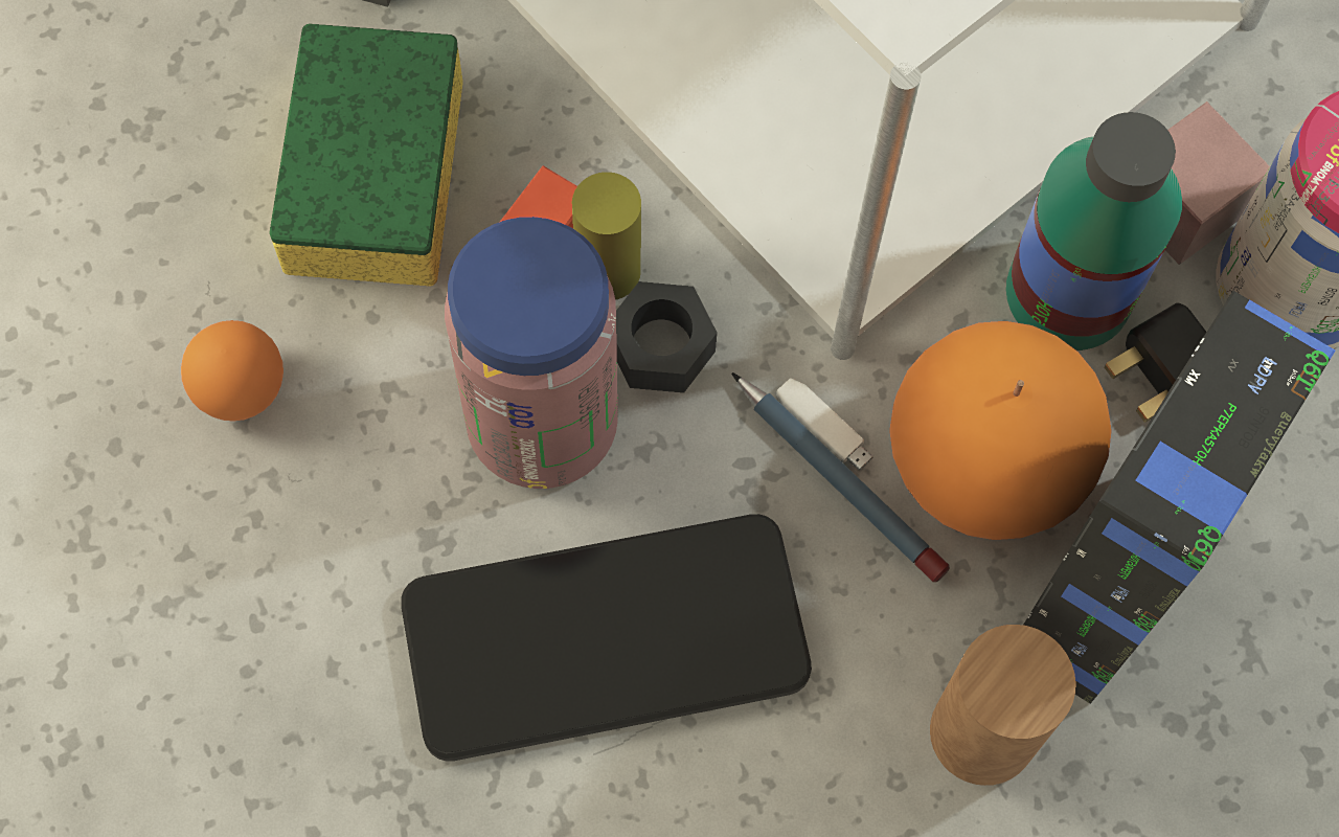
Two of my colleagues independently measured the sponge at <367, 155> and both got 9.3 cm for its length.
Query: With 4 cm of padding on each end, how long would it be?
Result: That comes to 17.3 cm.
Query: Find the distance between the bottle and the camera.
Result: The depth is 71.9 cm.
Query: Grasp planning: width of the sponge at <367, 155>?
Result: 6 cm
